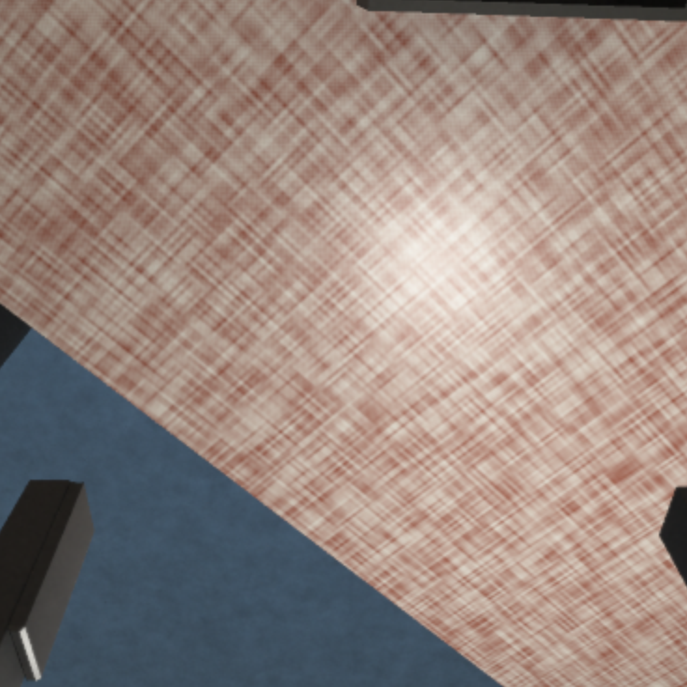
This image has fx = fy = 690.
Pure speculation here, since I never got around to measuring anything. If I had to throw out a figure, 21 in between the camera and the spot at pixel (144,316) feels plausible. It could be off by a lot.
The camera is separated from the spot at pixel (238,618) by 76.5 in.
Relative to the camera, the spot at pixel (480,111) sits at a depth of 16.9 in.
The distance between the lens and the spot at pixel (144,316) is 19.1 in.
